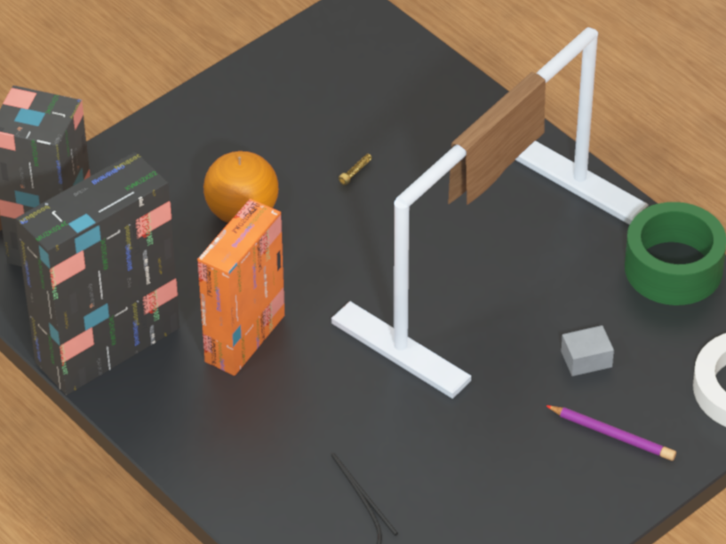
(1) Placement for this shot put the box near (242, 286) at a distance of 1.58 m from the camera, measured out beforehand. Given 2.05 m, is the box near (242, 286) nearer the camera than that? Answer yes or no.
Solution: yes
